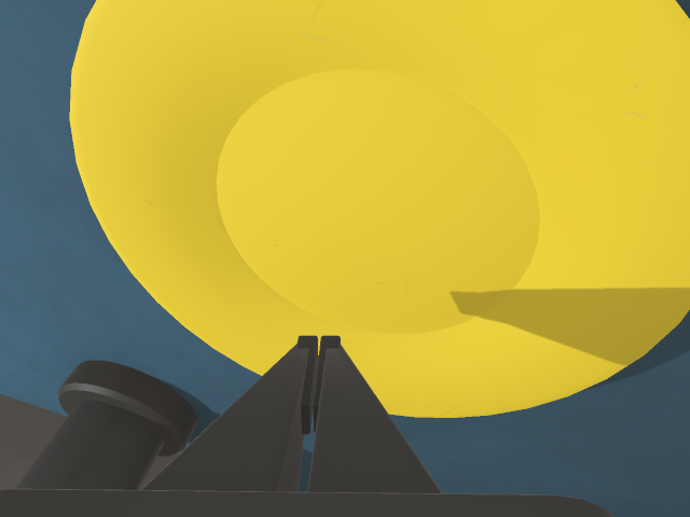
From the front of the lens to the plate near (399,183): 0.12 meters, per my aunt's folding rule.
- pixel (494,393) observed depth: 0.16 meters
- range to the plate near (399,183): 0.12 meters
